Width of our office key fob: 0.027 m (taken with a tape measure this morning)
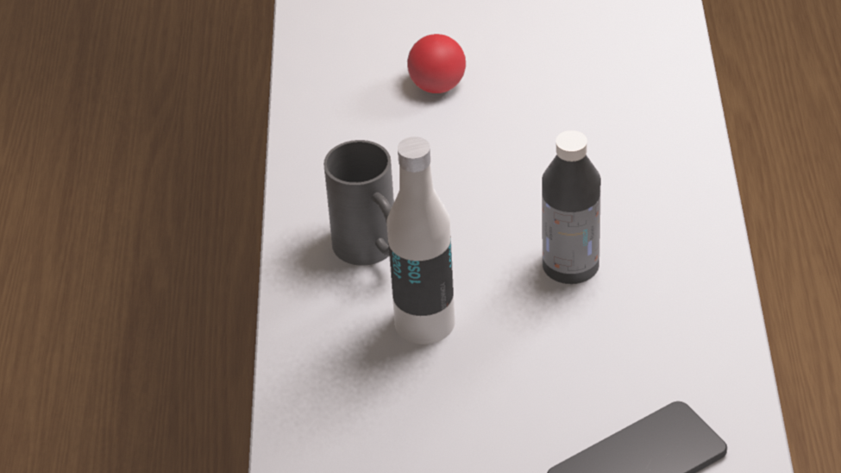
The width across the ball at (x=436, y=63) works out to 0.06 m.
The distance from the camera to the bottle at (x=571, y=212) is 2.01 m.
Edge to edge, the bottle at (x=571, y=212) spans 0.06 m.
